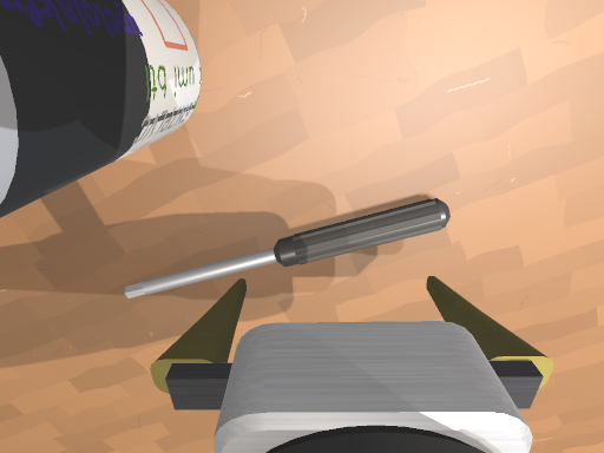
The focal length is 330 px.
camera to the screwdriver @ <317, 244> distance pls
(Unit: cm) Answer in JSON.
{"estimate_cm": 14.1}
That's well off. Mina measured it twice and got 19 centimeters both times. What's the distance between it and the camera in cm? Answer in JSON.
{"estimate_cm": 19}
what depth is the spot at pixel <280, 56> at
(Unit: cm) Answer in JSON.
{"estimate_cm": 16.4}
